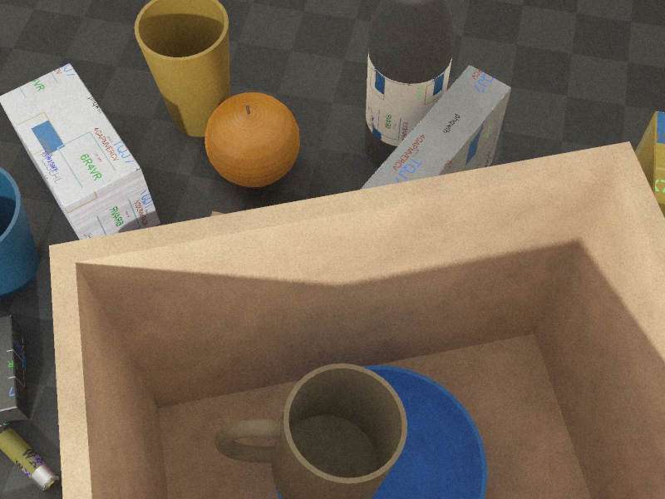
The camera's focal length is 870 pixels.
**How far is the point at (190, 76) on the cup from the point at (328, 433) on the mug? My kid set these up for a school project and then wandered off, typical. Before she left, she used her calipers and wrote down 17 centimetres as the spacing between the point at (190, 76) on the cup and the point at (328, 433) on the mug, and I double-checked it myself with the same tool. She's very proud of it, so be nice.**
17 centimetres.

